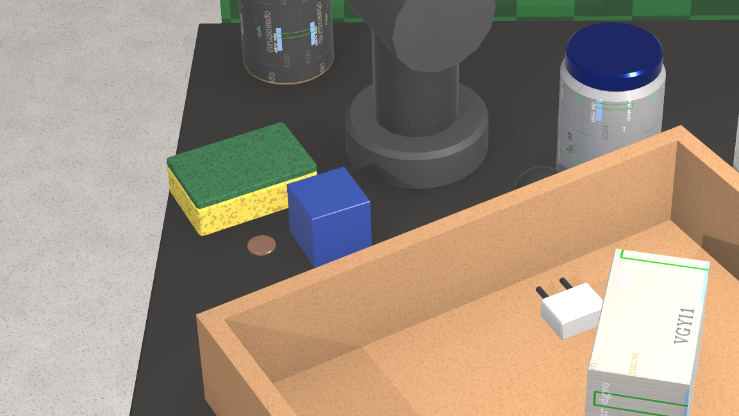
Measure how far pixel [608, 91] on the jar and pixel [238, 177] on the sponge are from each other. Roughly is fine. About 27 centimeters.
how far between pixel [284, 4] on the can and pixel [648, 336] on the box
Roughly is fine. About 45 centimeters.
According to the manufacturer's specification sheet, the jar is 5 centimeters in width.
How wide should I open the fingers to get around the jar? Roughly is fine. 5 centimeters.
